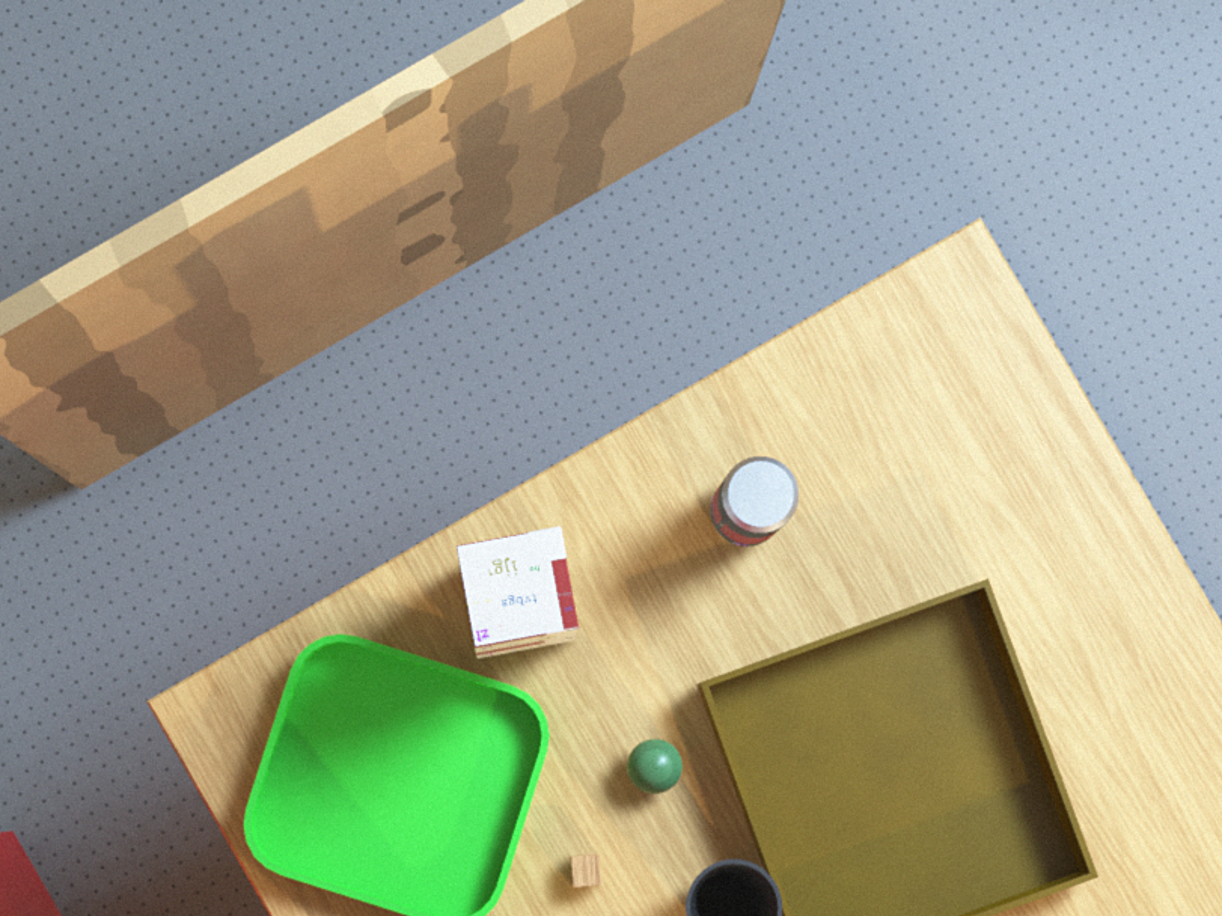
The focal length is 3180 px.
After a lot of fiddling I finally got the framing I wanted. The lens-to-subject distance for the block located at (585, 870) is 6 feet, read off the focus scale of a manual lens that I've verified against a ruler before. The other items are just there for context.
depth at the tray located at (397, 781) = 6 feet
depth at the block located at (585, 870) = 6 feet
